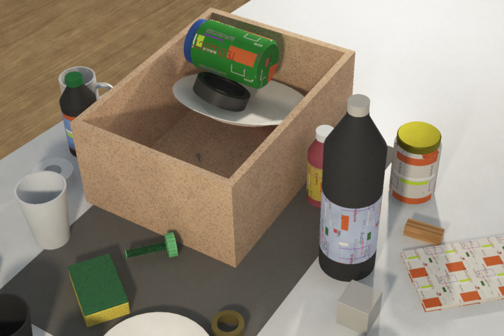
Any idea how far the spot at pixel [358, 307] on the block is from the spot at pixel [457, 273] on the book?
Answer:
approximately 7.5 inches
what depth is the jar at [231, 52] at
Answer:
approximately 56.6 inches
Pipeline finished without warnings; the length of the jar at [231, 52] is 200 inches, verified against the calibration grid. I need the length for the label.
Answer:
200 inches can't be right. It looks like about 6.5 inches.
